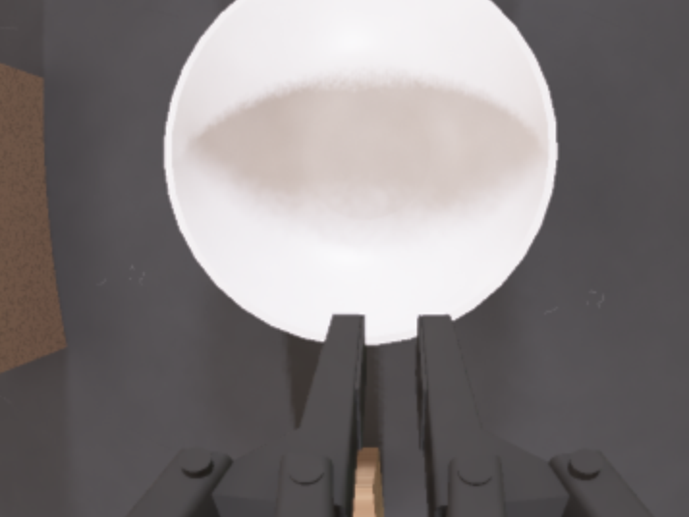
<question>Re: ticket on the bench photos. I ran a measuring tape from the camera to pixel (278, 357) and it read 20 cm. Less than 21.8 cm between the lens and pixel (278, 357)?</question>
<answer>yes</answer>
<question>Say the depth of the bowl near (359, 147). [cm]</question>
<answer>18.5 cm</answer>
